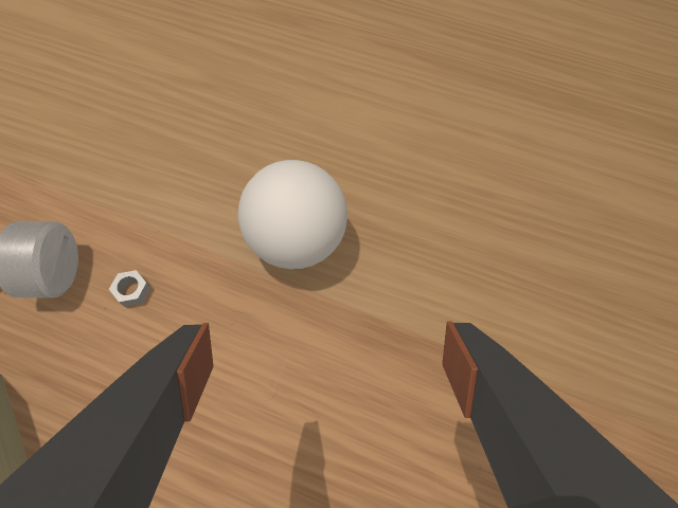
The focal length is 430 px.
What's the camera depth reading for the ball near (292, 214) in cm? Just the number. 19.5
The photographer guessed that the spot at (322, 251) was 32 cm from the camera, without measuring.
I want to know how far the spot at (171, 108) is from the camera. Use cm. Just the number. 28.4
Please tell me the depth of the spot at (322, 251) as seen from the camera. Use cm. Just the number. 21
